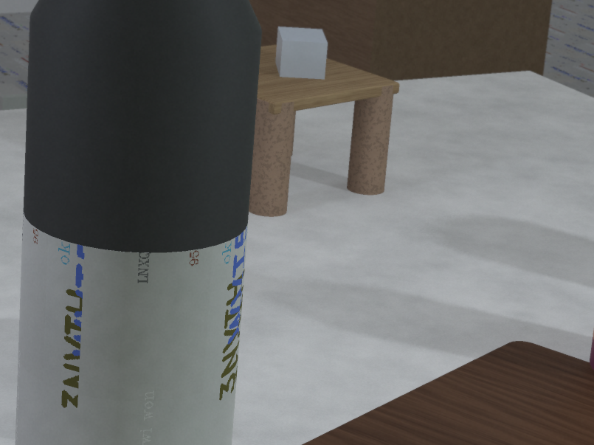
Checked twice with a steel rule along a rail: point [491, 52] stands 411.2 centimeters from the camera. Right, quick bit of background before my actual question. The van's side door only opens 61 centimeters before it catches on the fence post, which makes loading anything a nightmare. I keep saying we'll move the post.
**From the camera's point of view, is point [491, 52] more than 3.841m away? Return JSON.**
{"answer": true}

